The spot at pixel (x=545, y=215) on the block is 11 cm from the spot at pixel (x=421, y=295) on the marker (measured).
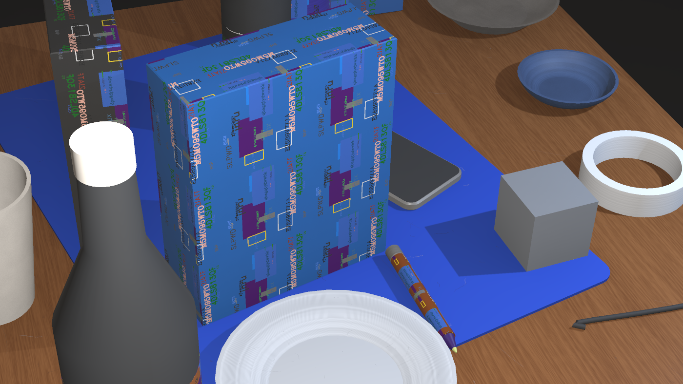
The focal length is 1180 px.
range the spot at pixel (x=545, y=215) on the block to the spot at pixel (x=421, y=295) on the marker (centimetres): 11
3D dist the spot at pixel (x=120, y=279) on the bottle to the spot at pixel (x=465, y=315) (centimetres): 36
